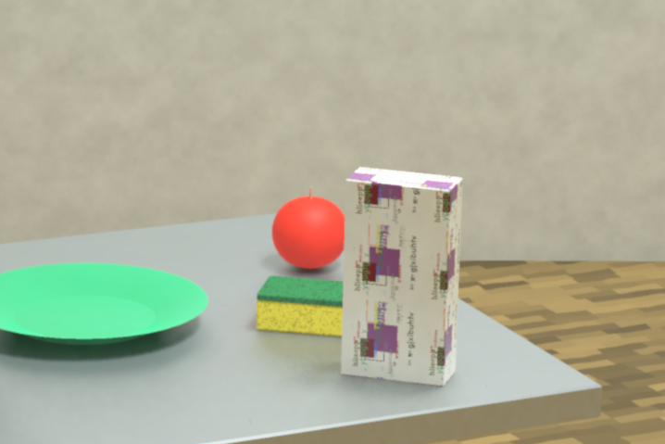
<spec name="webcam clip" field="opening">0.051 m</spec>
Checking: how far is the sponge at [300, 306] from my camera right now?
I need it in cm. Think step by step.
True span: about 7.5 cm
Endpoints: (257, 302), (342, 308)
Span in pixels = sqrt((342 - 257)^2 + (308 - 302)^2) = 85 px
Focal length: about 2950 px
Depth = focal length * true span / span in pixels = 2950 * 7.5 / 85 = 260.3 cm
